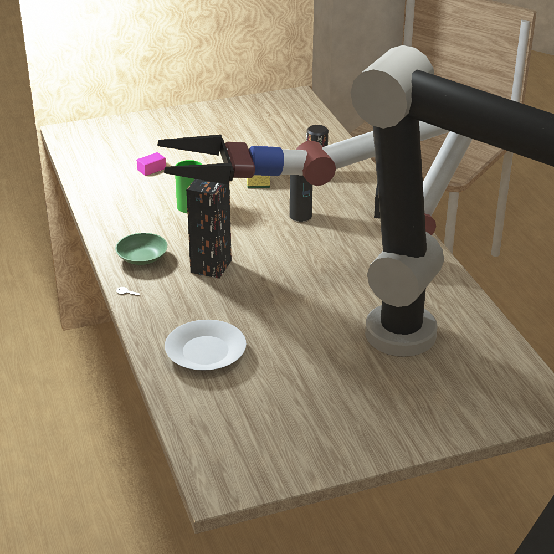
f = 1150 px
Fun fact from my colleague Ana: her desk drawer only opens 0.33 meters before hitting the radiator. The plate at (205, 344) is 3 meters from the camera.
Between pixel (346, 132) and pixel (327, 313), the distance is 1.05 meters.
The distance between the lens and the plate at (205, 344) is 3 meters.
